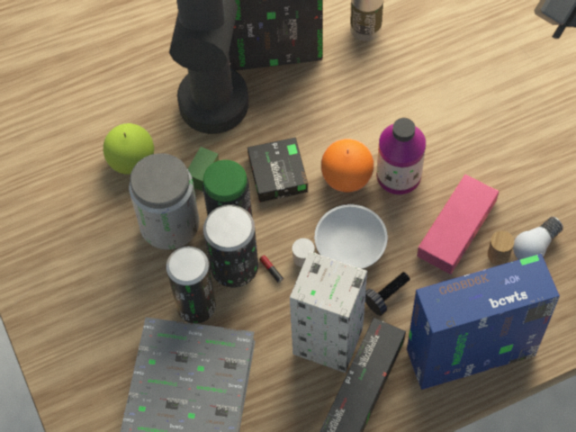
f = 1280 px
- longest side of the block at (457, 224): 0.4 ft
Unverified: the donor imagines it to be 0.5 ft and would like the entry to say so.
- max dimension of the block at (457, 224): 0.4 ft
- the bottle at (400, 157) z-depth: 5.6 ft
